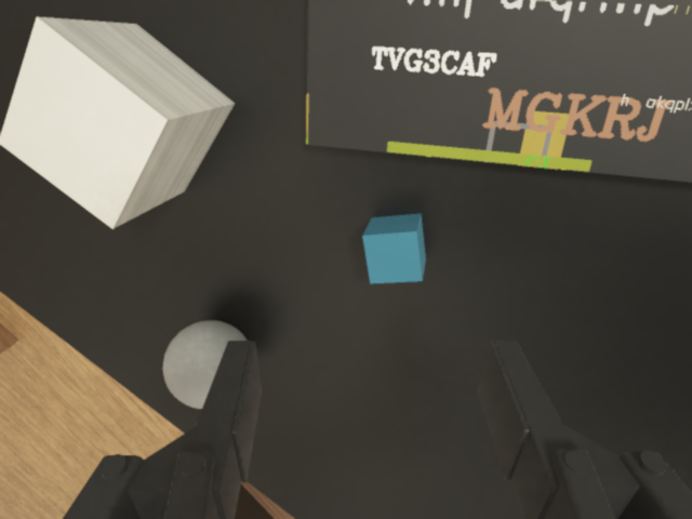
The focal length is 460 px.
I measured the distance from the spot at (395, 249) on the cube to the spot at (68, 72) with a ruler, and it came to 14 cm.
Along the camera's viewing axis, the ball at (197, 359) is 22.8 cm out.
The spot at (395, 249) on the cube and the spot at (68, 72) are 14 cm apart.
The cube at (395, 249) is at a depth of 19.9 cm.
